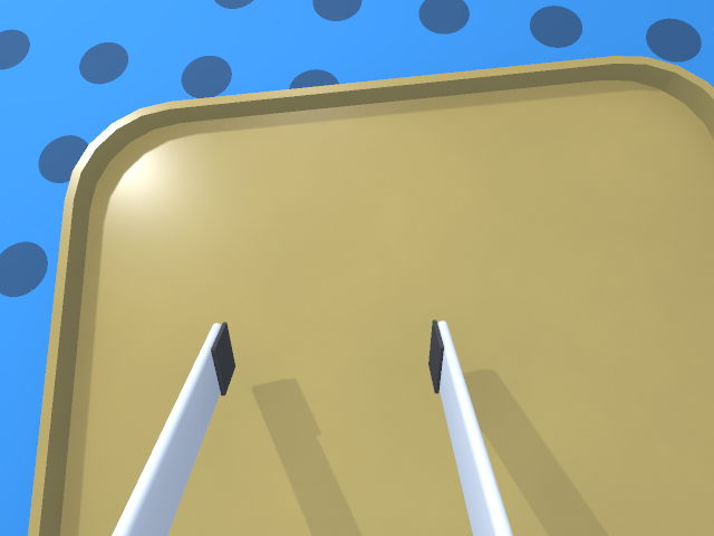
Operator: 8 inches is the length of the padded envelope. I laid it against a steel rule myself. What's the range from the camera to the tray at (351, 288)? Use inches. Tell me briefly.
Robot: The range from the camera to the tray at (351, 288) is 6.8 inches.
